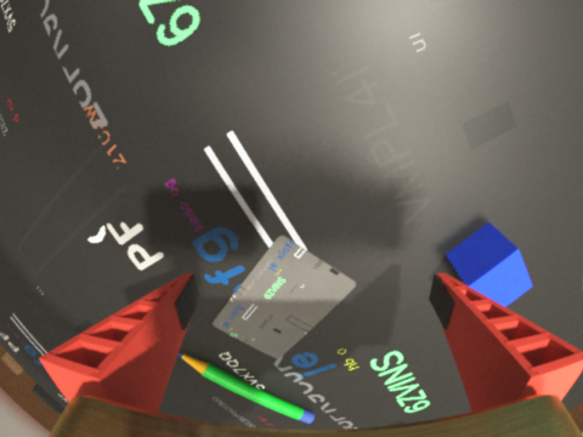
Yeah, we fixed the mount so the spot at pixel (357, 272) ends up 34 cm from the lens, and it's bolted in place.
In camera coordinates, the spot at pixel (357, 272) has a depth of 34 cm.
